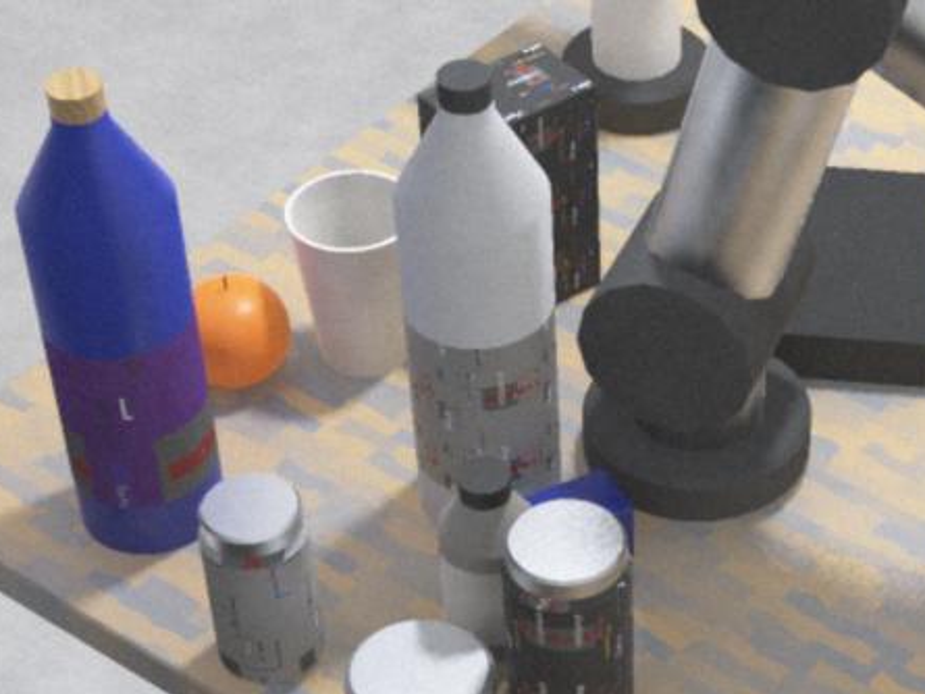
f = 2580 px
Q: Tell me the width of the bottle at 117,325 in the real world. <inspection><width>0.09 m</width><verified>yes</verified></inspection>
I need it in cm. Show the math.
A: Physical span = 9.0 cm, as given
No estimate is needed, so the answer is 9.0 cm.
